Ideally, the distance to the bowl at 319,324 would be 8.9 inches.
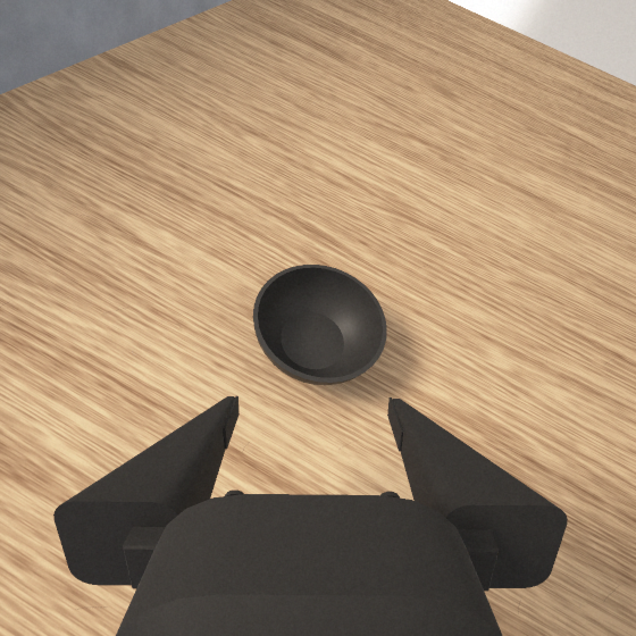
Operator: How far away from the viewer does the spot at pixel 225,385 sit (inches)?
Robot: 9.3 inches.
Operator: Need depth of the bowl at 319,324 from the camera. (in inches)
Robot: 10.7 inches.
